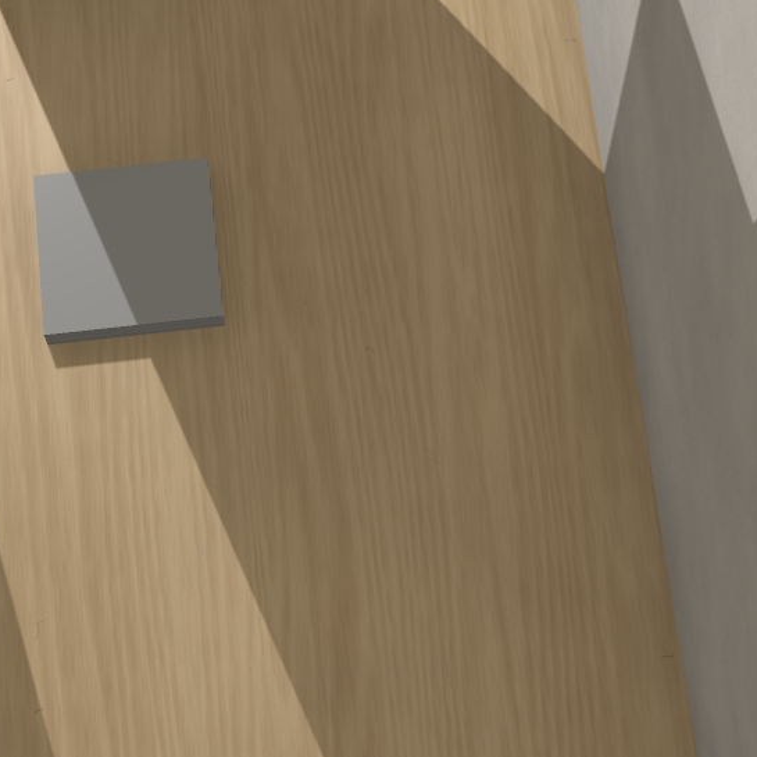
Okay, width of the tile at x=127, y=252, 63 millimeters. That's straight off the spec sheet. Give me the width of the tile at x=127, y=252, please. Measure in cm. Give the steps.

Real span = 6.3 cm (from the question)
No estimate is needed, so the answer is 6.3 cm.
